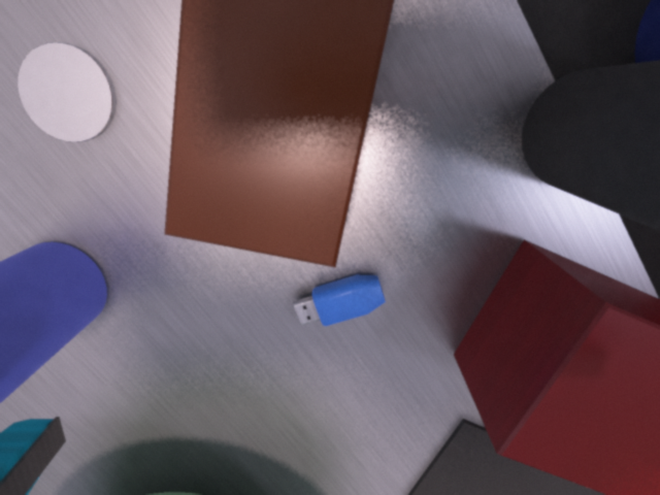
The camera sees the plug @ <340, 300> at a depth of 125 millimetres.
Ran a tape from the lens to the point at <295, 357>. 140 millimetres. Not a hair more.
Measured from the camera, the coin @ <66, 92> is 113 millimetres away.
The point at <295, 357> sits 140 millimetres from the camera.
